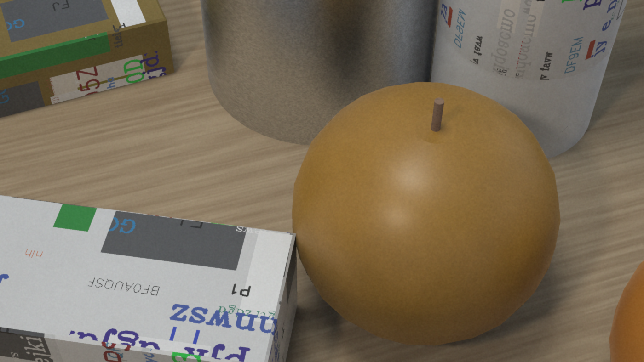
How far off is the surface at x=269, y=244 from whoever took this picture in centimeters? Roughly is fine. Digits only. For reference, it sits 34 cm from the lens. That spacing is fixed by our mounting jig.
34
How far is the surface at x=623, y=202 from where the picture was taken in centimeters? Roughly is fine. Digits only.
41
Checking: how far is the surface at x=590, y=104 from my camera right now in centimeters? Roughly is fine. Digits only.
42
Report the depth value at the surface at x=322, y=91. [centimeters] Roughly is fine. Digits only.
41
